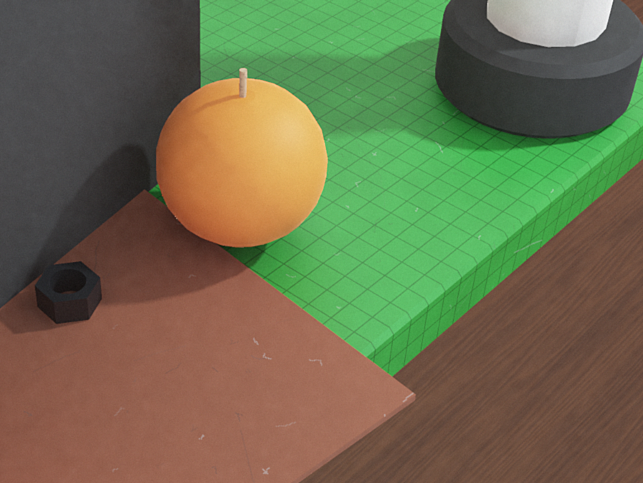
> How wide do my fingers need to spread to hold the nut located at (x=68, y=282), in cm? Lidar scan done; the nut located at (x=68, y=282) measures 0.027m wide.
2.7
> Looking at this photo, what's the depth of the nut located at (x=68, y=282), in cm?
50.2
